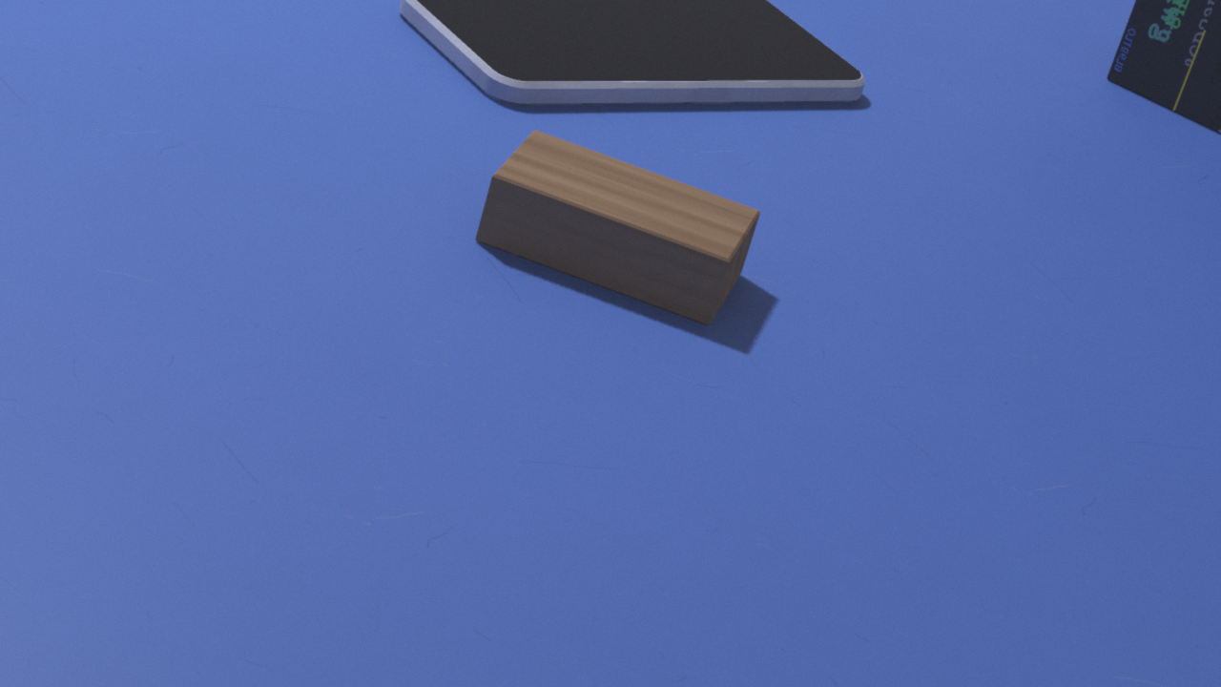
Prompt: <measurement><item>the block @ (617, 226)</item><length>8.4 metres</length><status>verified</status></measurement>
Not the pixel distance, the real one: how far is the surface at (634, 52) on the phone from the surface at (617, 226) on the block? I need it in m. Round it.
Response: 0.16 metres

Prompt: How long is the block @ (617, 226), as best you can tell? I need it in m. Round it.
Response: I think there's been a mix-up: it looks like 0.07 metres, not 8.4 metres.

